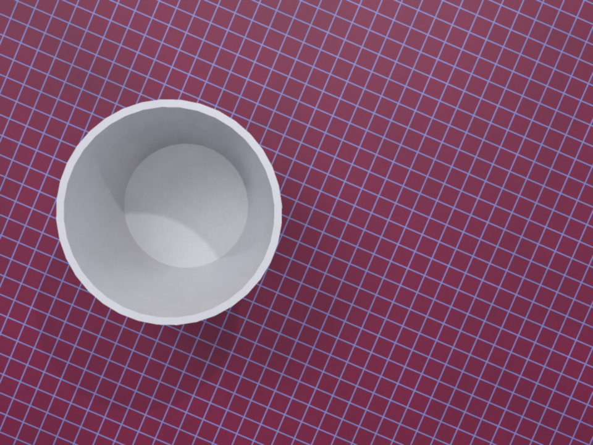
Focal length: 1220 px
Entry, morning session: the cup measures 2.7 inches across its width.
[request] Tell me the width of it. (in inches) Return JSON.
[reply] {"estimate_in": 2.7}
